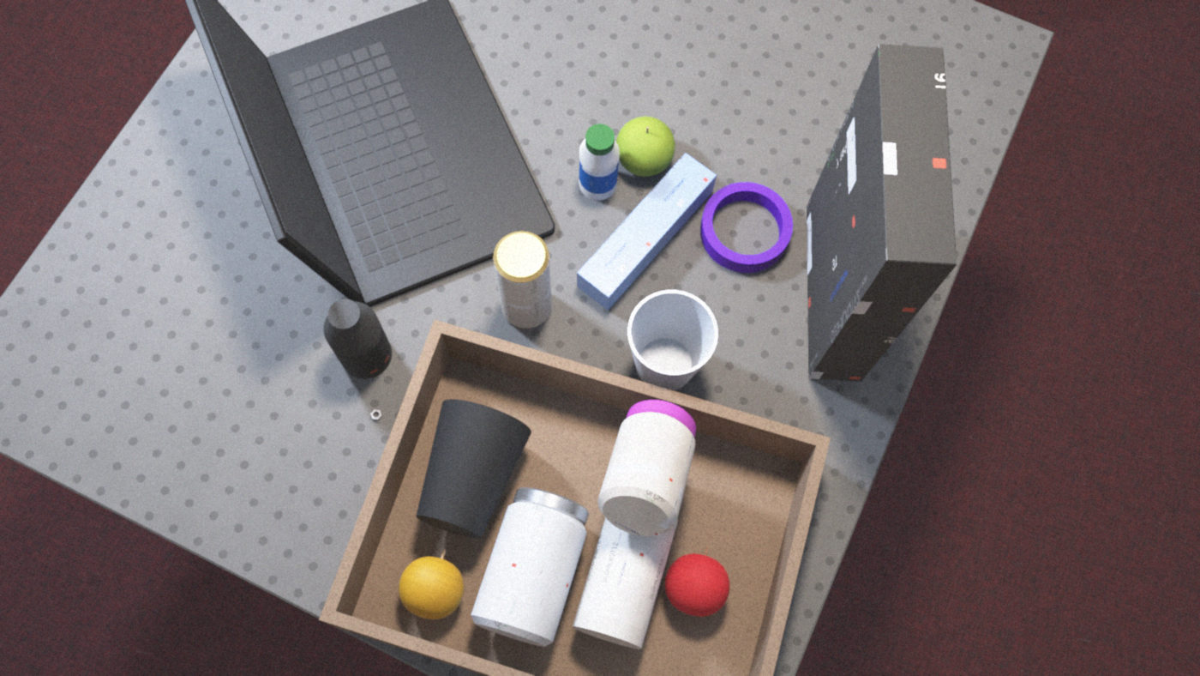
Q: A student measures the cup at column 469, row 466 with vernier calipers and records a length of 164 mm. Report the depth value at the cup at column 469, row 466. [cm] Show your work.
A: Actual span = 16.4 cm (given)
Edge pixels: (448, 531), (490, 408)
Span in pixels = √((490 - 448)² + (531 - 408)²) = 130 px
Focal length ≈ 1100 px
Distance = focal length × actual span / span in pixels = 1100 × 16.4 / 130 = 138.8 cm
